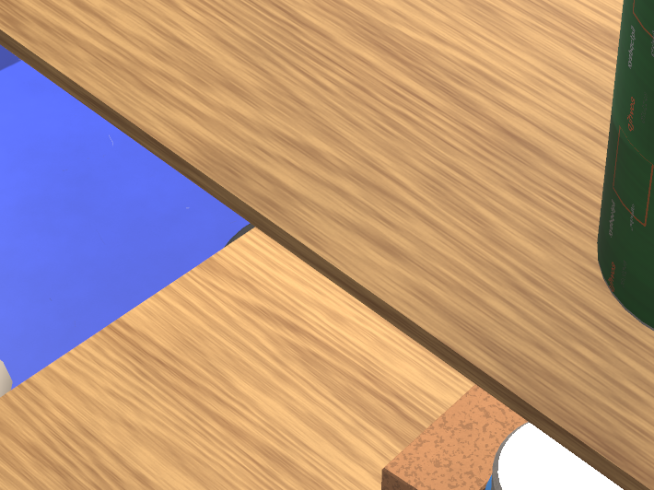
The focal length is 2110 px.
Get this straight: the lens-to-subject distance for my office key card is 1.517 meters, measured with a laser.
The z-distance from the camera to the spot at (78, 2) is 0.662 meters.
